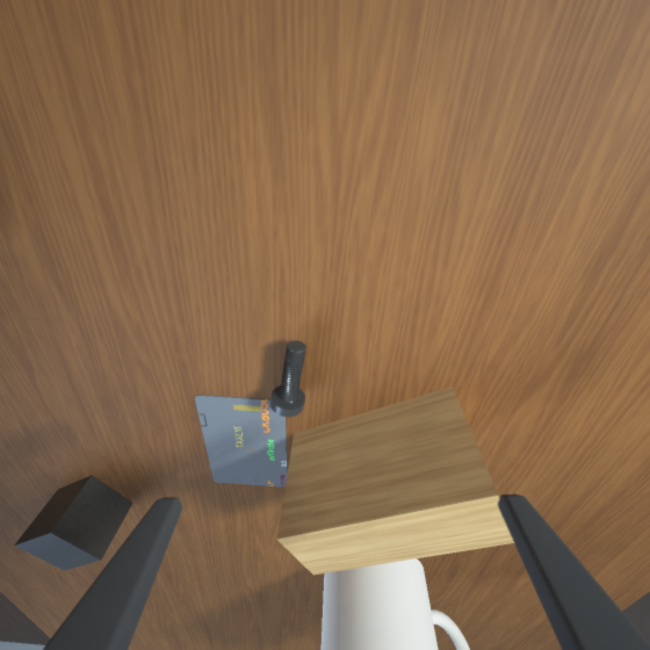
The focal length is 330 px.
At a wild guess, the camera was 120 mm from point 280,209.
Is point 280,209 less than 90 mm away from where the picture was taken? nope
